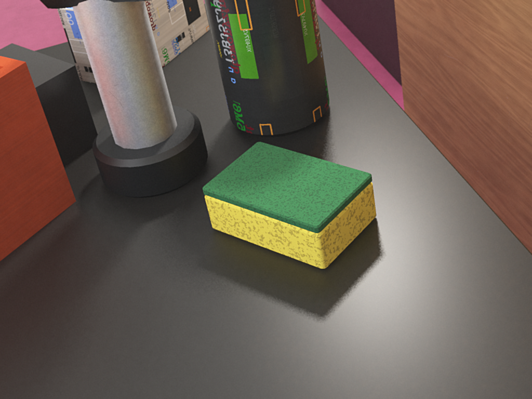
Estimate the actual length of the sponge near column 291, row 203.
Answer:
106 millimeters
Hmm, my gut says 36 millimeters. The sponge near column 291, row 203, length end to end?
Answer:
106 millimeters
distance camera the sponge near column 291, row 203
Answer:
577 millimeters
